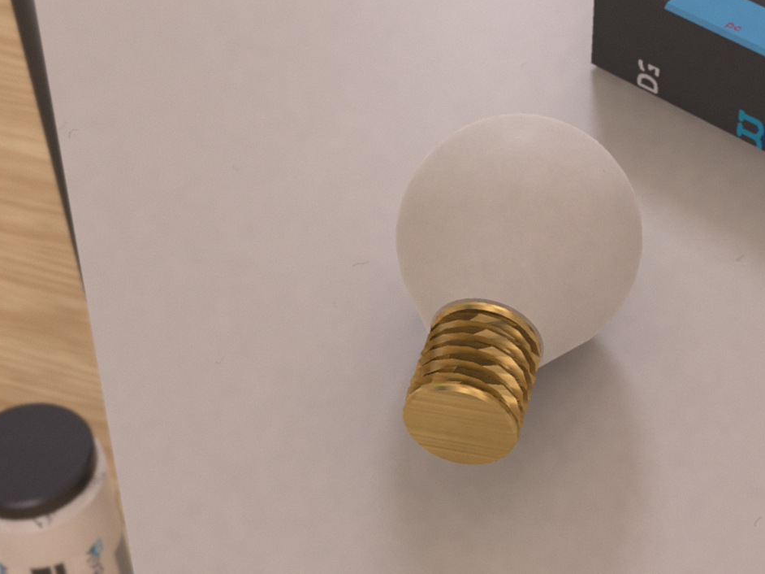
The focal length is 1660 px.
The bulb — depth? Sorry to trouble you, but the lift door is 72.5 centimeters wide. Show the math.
True size: about 3.4 cm
Edge pixels: (409, 292), (633, 283)
Apparent size = sqrt((633 - 409)^2 + (292 - 283)^2) = 224 px
Distance = focal length * true size / apparent size = 1660 * 3.4 / 224 = 25.2 cm
